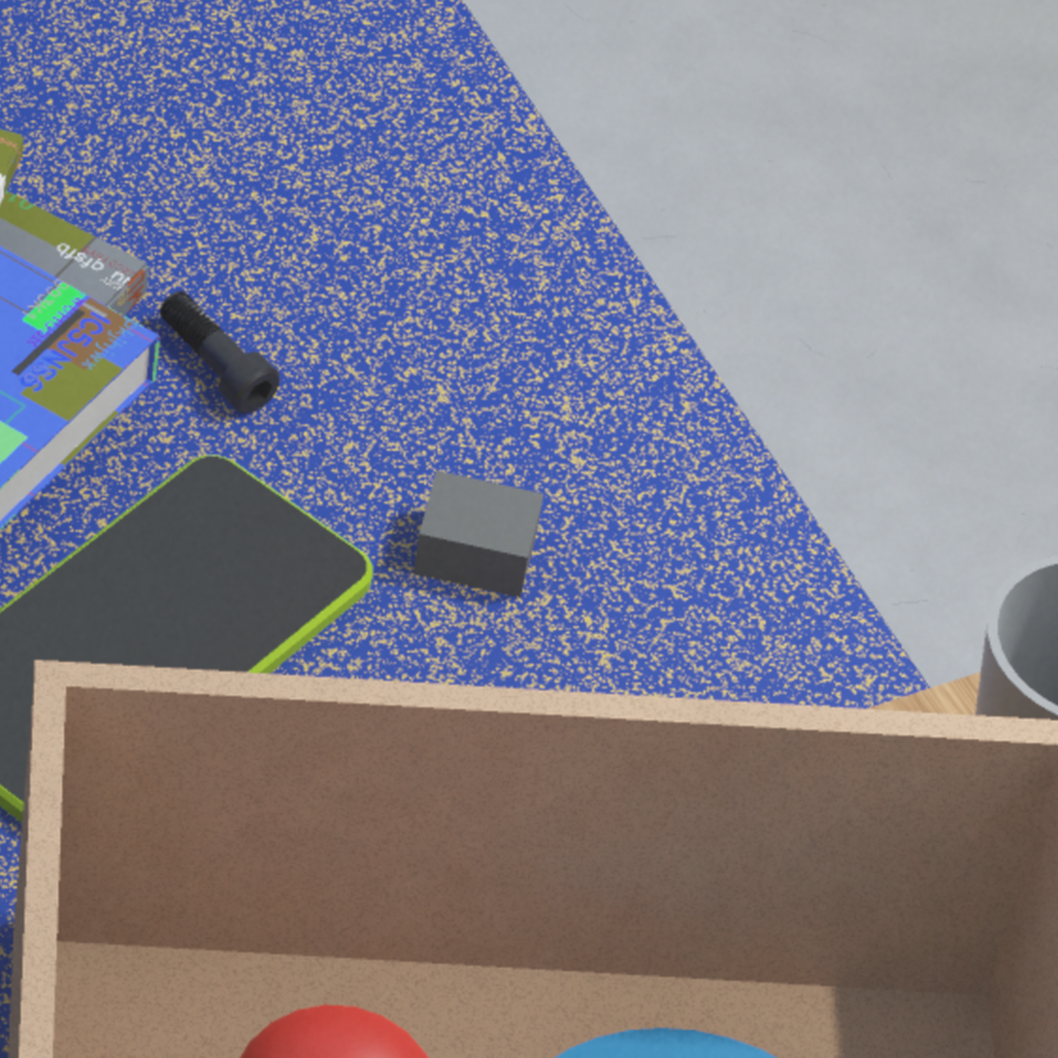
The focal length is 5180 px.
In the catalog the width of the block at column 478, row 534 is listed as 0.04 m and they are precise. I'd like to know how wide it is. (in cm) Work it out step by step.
Physical span = 4.0 cm, as given
No estimate is needed, so the answer is 4.0 cm.
